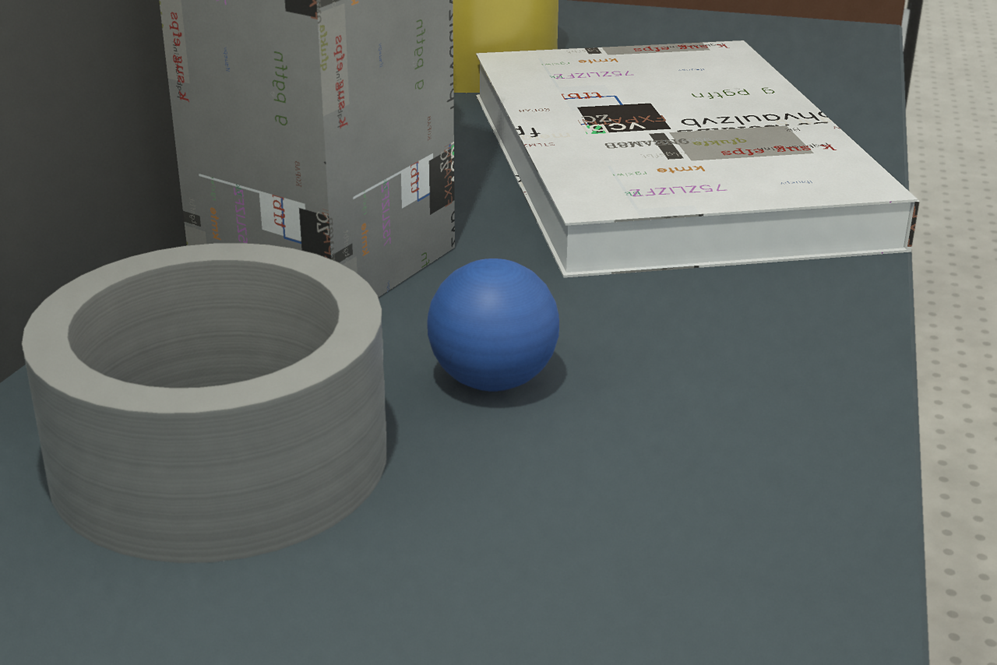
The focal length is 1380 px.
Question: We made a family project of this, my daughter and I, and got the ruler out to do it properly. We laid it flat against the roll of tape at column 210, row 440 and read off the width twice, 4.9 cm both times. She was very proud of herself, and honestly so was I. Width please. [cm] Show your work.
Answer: Physical span ~ 4.9 cm (given)
There's nothing to calculate: the width is 4.9 cm.
